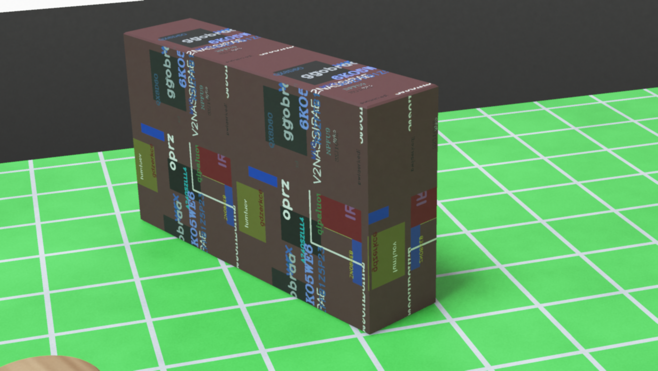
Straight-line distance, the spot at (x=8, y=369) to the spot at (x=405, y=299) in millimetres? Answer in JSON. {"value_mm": 183}
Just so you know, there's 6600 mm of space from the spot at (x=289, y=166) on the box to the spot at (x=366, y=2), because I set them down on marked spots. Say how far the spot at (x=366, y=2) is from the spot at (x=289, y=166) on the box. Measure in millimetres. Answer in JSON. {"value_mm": 6600}
